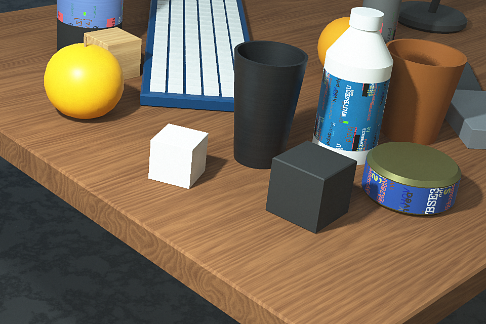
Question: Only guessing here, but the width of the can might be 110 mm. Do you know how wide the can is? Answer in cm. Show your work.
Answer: Distance: about 75.3 cm
Endpoints: (364, 168), (458, 189)
Size in the image = sqrt((458 - 364)^2 + (189 - 168)^2) = 96 px
Focal length: about 860 px
True size = distance * size in the image / focal length = 75.3 * 96 / 860 = 8.4 cm
